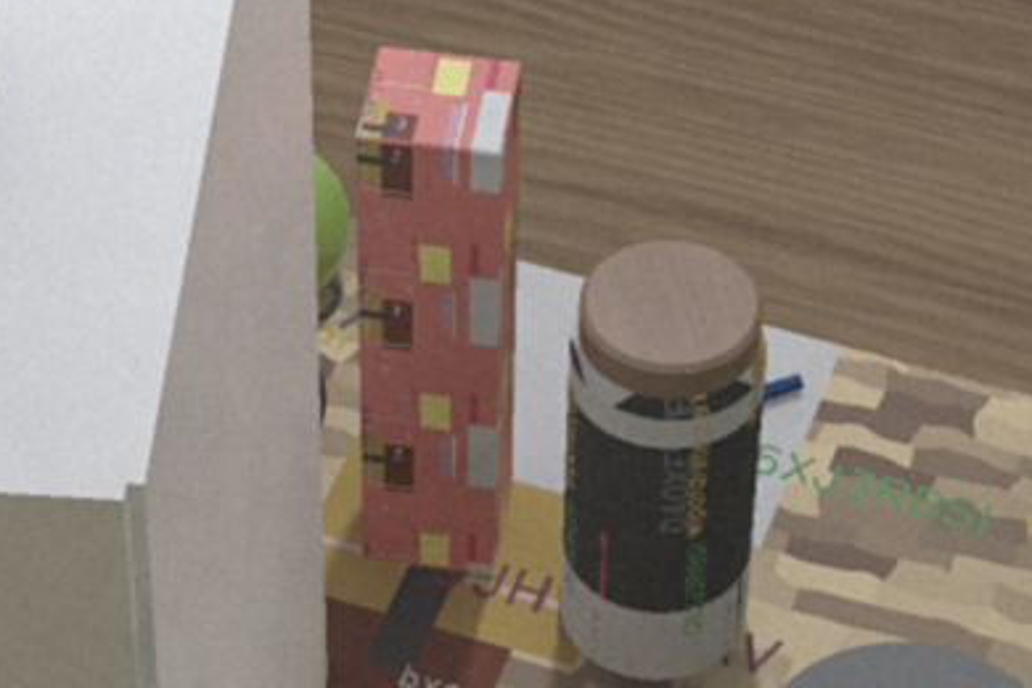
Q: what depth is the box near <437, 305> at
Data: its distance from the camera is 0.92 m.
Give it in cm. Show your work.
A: Depth = 92.0 cm (as stated)
So the depth is 92.0 cm.
